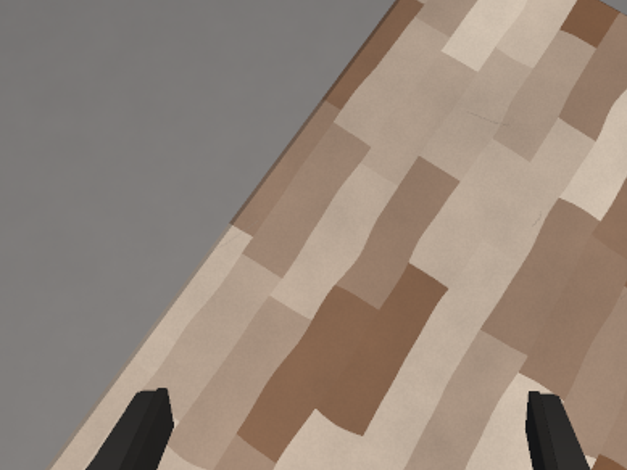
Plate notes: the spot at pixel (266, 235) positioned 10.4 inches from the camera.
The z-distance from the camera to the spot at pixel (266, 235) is 10.4 inches.
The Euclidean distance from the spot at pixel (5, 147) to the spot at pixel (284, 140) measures 19.5 inches.
